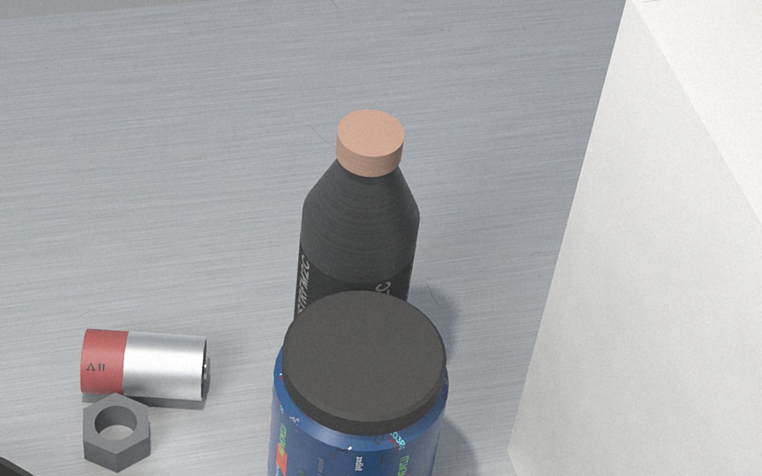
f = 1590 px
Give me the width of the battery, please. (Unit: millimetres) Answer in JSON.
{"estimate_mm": 32}
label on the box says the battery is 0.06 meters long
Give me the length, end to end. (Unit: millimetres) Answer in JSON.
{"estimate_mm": 60}
